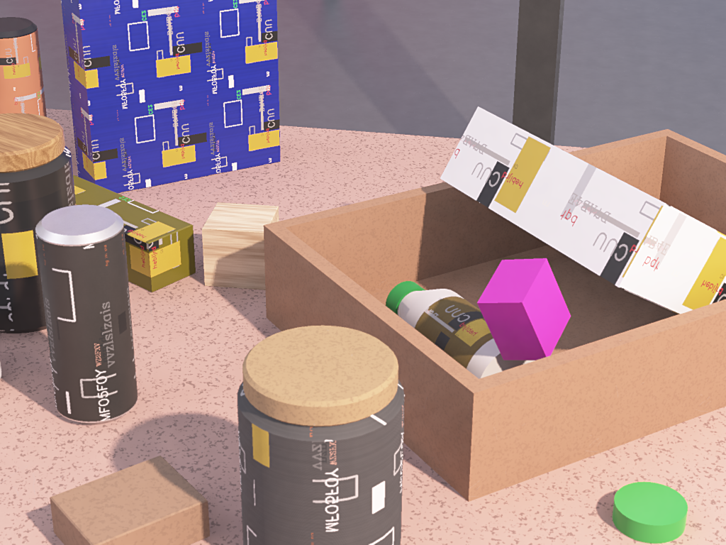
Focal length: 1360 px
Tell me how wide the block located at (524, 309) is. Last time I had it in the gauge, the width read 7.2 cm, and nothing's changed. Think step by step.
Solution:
Real size = 7.2 cm (as stated)
So the width is 7.2 cm.
